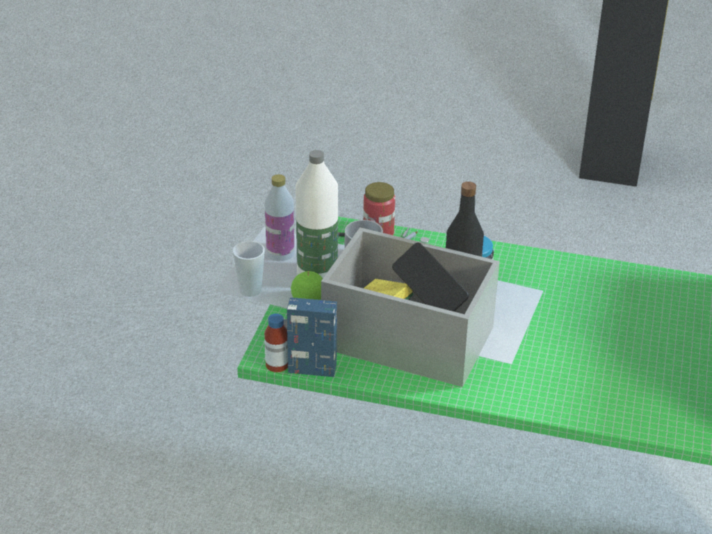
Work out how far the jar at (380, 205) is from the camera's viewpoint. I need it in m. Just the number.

2.84

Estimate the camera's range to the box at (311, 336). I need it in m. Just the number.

2.48

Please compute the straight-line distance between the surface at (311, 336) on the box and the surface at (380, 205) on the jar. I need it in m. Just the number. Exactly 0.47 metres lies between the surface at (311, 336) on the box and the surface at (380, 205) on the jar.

0.47

